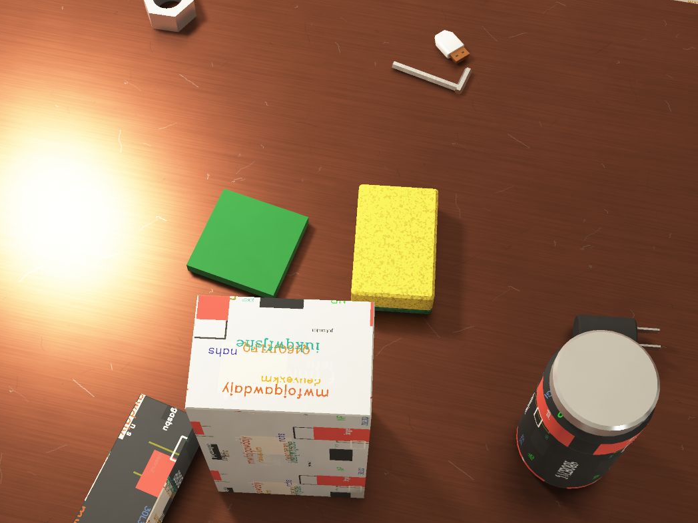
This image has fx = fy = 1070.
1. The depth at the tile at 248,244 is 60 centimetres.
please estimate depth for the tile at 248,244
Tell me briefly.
60 centimetres, going by the figure you gave.
